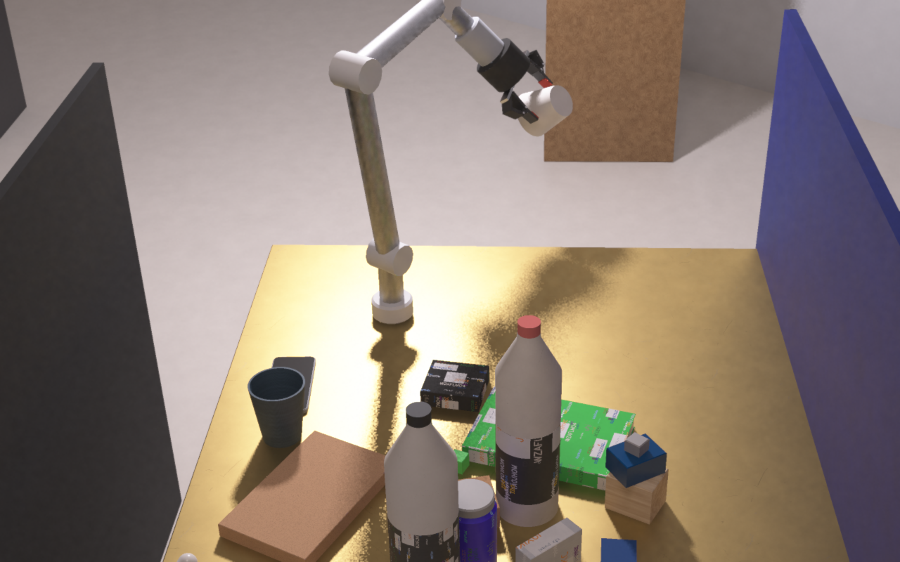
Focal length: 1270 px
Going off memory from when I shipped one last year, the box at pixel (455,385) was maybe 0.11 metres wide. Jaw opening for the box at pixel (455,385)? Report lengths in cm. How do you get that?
Depth: about 198.0 cm
Endpoints: (424, 381), (485, 389)
Size in the image = sqrt((485 - 424)^2 + (389 - 381)^2) = 62 px
Physical size = depth * size in the image / focal length = 198.0 * 62 / 1270 = 9.7 cm
